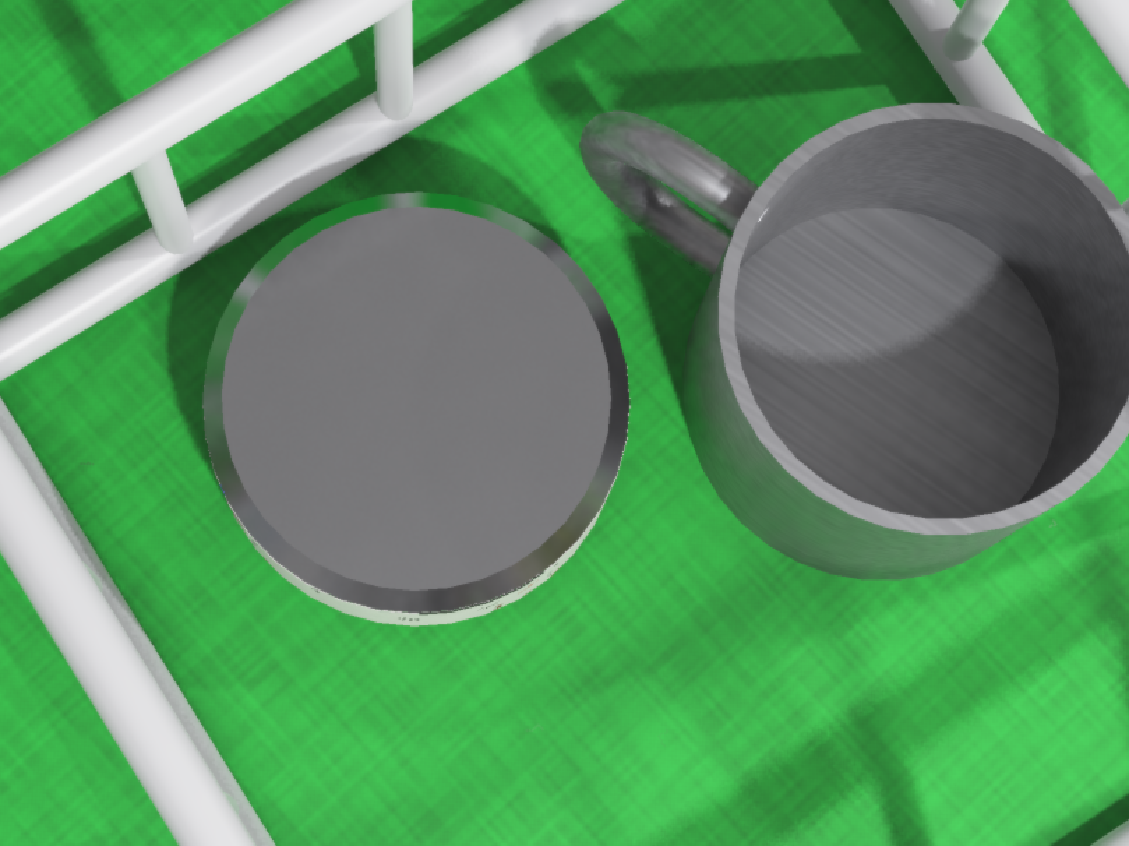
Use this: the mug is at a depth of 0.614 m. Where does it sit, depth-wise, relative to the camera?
0.614 m
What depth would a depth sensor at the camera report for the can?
about 0.578 m
